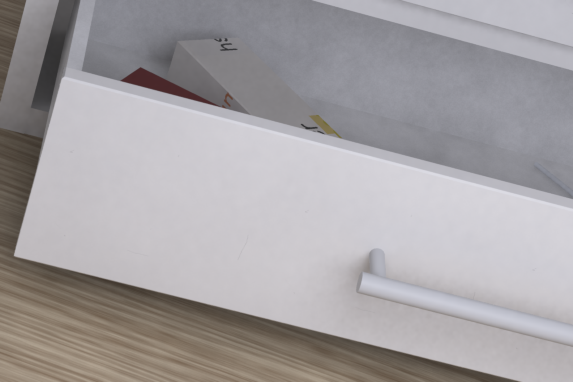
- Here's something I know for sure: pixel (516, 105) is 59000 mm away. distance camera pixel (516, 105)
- That 59000 mm doesn't fit this picture. I'd estimate 1331 mm.
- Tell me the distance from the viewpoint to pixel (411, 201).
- 1070 mm
